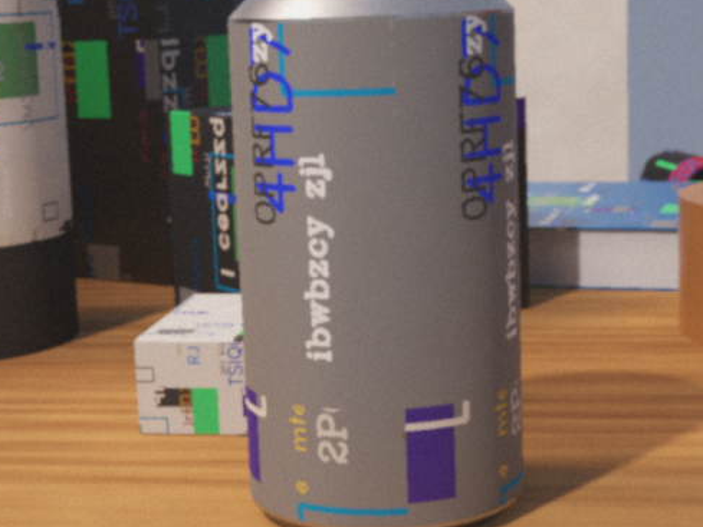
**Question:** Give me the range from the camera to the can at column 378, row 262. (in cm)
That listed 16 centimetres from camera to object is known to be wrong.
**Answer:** 34 centimetres

